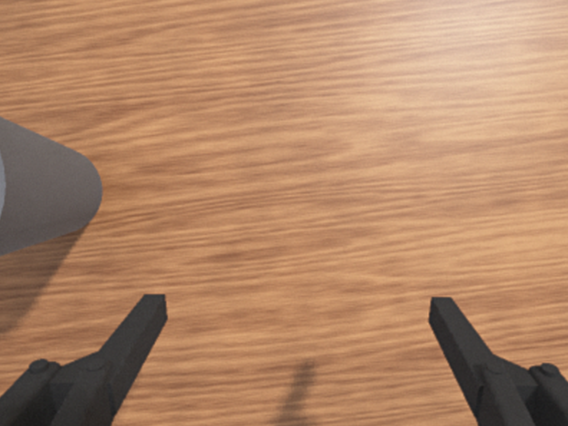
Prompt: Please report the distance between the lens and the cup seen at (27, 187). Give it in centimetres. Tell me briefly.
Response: Roughly 19.6 centimeters.

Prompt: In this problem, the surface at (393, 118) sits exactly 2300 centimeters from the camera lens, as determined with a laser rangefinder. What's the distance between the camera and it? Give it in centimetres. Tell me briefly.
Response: About 27.4 centimeters, going by the photo. Is 2300 centimeters a typo?

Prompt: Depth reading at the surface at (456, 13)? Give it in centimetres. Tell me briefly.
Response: That's 27.1 centimeters.

